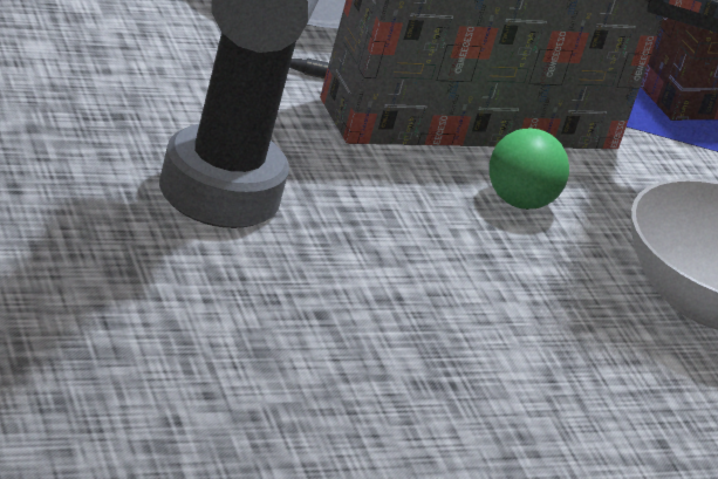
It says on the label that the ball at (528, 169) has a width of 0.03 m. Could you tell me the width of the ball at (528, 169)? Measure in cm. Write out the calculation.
Real span ≈ 3.0 cm, as given
So the width is 3.0 cm.
